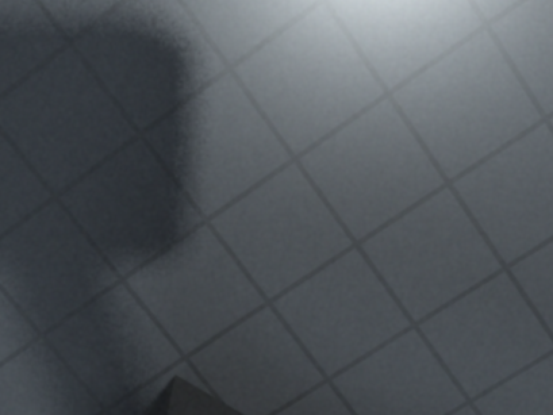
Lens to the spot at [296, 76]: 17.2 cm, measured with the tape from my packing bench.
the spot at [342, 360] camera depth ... 19 cm
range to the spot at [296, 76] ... 17.2 cm
